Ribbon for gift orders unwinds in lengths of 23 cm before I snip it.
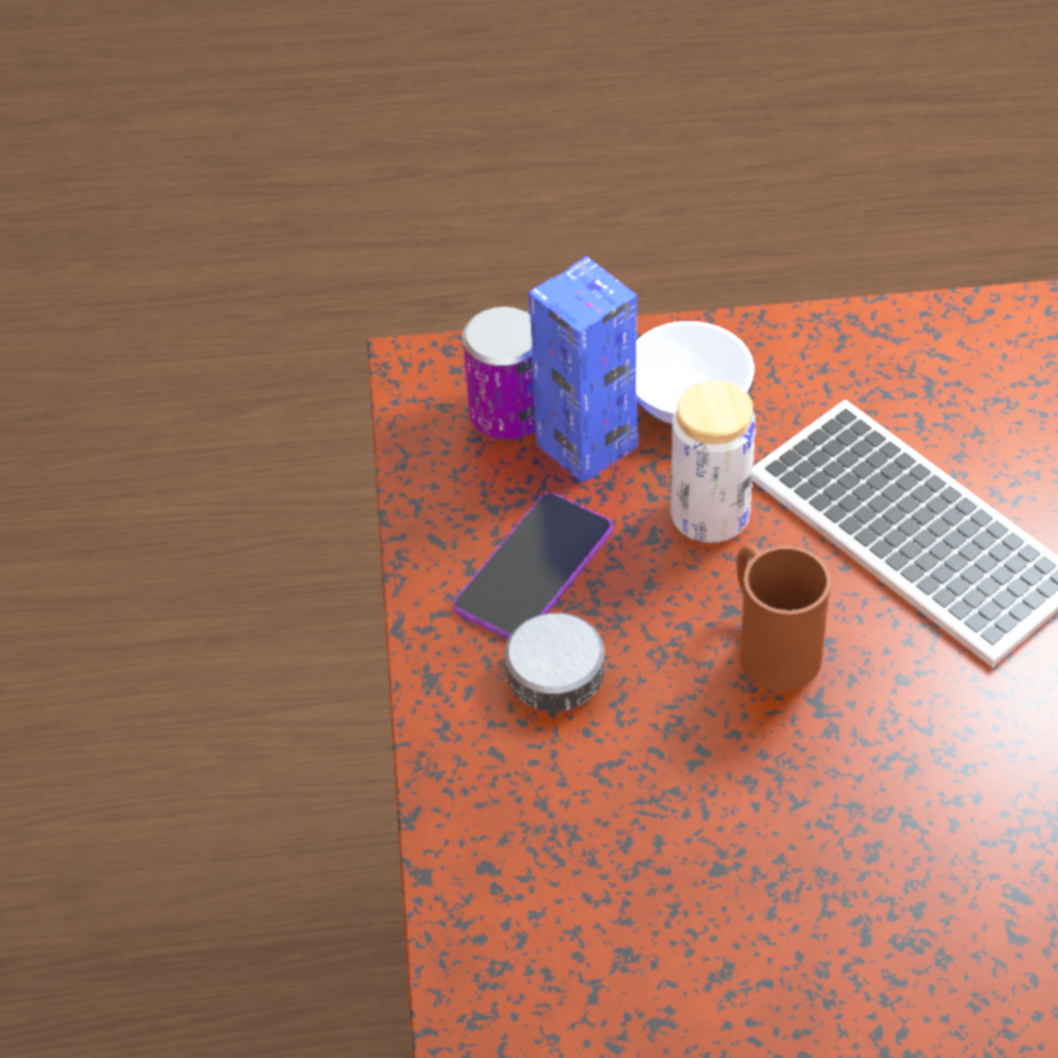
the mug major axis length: 13 cm.
